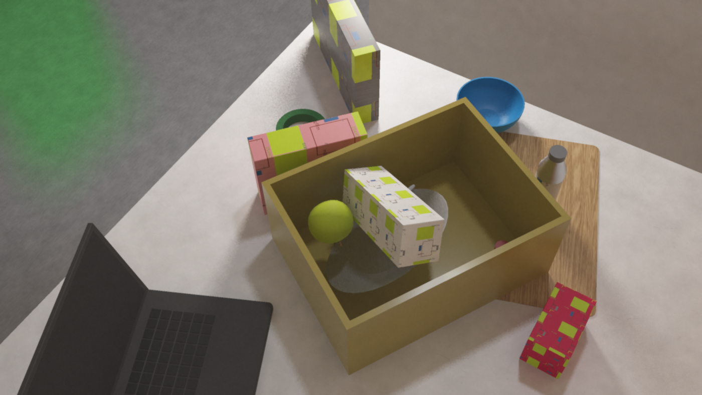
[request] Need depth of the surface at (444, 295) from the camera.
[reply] Maybe 42.7 inches.
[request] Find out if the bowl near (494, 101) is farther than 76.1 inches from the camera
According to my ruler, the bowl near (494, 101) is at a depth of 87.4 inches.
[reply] yes
